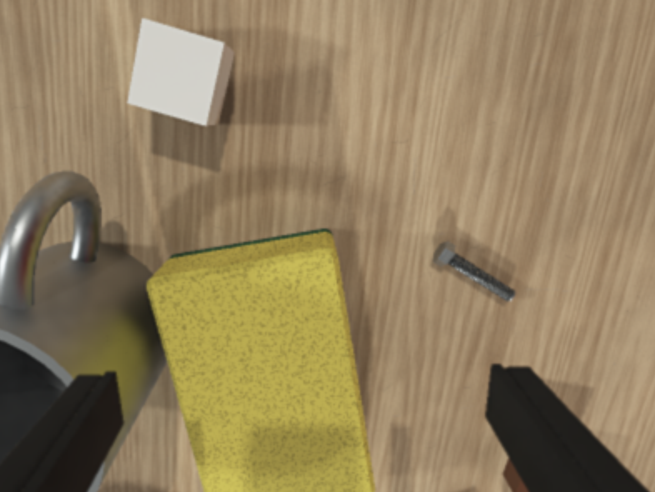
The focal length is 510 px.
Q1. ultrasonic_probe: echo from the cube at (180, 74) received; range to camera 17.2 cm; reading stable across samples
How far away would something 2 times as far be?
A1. Going by the figure you gave, it's 34.4 cm.

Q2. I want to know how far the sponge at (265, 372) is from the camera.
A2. The sponge at (265, 372) sits 19.2 cm from the camera.

